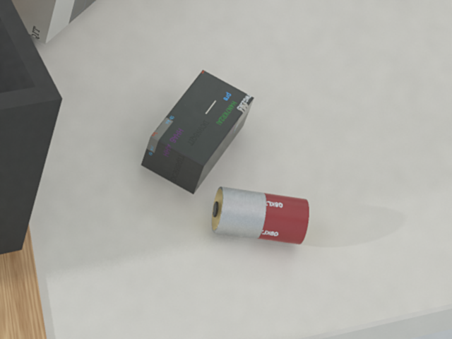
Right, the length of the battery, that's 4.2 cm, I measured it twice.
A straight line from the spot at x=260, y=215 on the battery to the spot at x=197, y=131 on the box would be 5 cm long.
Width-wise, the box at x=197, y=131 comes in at 3.1 cm.
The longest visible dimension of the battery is 4.2 cm.
